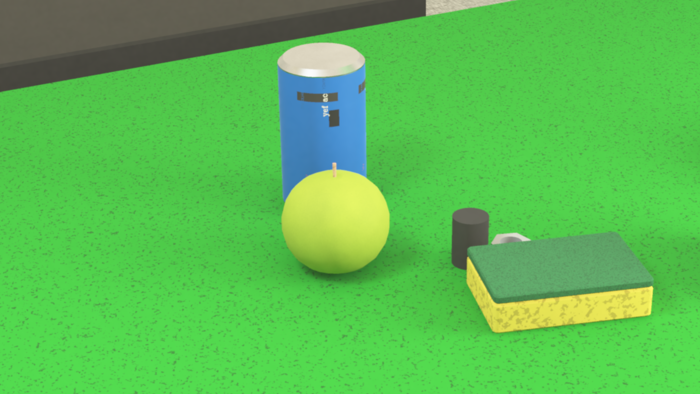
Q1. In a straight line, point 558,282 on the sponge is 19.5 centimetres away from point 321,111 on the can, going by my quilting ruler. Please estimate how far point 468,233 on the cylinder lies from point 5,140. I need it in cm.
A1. 39.1

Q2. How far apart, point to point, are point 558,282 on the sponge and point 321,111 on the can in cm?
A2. 19.5

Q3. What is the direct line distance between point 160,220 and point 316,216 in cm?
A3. 14.7

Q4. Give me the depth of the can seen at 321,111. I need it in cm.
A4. 88.6

